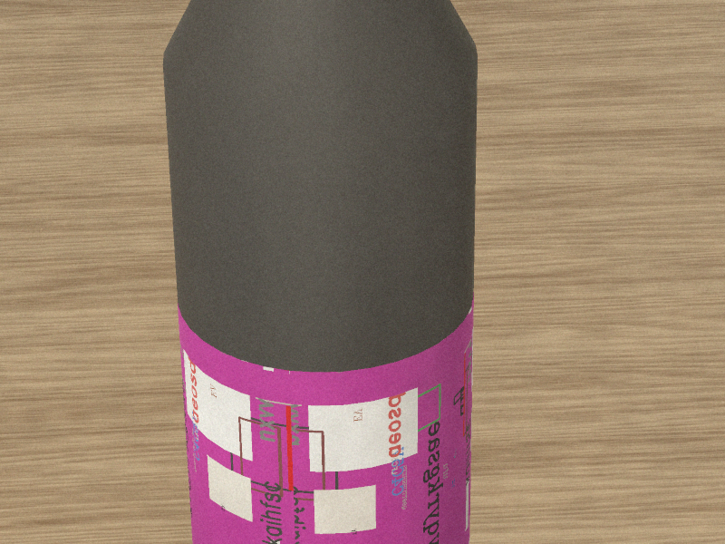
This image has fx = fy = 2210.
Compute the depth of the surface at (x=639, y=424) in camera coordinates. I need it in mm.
Around 2365 mm
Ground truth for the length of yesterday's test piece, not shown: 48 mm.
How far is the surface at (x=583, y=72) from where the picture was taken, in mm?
Around 3112 mm
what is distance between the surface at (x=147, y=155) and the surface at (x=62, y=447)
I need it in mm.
Around 662 mm
